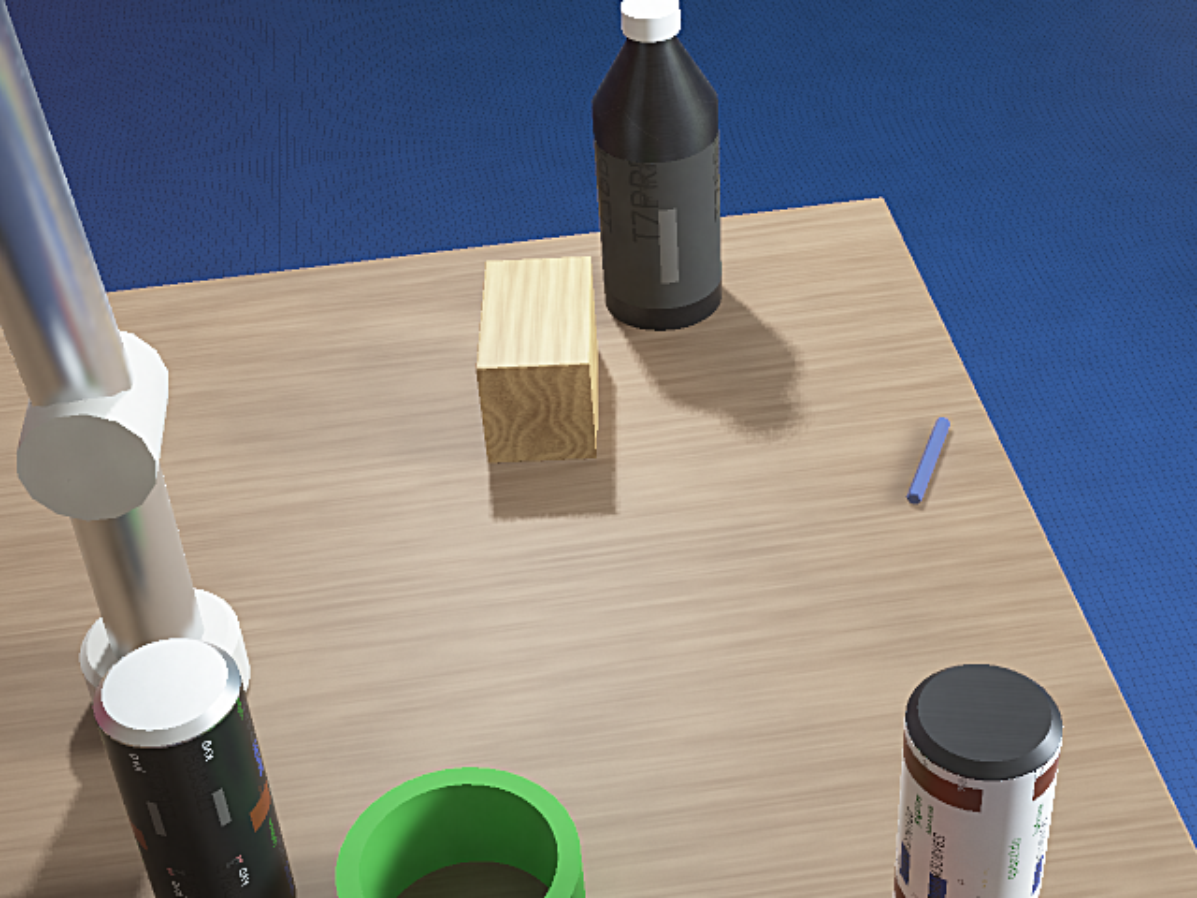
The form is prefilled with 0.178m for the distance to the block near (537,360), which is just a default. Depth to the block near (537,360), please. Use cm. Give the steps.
Physical span ~ 6.0 cm
Opposite edges: (477, 362), (597, 357)
Span in pixels = sqrt((597 - 477)**2 + (362 - 357)**2) = 120 px
Focal length ~ 1870 px
Distance from the camera = focal length * physical span / span in pixels = 1870 * 6.0 / 120 = 93.5 cm
